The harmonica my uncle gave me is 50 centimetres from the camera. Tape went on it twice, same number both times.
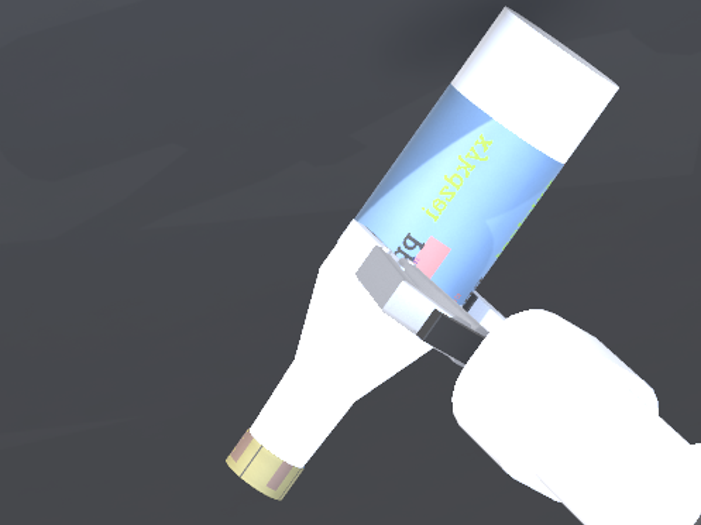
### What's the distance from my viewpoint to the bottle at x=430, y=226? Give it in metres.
approx. 1.37m

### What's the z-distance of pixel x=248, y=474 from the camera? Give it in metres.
approx. 1.4m

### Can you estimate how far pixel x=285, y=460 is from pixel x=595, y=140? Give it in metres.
approx. 0.26m

